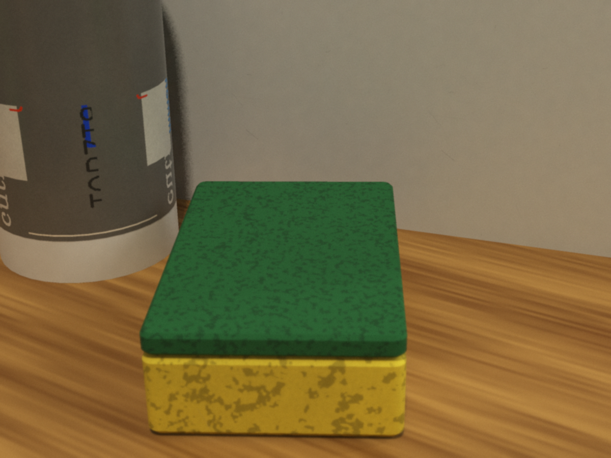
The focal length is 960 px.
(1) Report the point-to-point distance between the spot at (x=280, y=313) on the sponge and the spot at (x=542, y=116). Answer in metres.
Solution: 0.129
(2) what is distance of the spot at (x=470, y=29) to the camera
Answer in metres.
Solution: 0.311
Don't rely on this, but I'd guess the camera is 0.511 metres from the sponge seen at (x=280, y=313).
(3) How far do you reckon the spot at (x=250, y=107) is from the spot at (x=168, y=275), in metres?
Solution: 0.112
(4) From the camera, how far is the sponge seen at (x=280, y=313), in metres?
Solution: 0.235
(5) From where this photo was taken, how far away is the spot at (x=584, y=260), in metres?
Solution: 0.324
